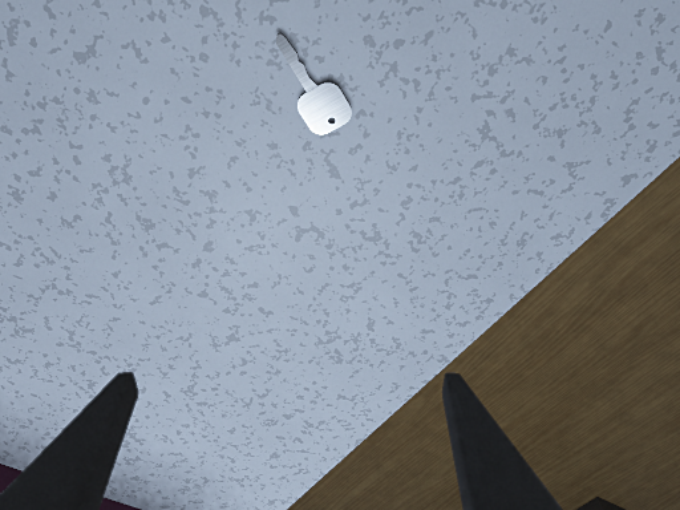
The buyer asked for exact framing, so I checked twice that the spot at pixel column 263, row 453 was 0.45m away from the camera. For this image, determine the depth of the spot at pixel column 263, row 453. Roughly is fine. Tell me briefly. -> The distance from the camera to the spot at pixel column 263, row 453 is 0.45m.
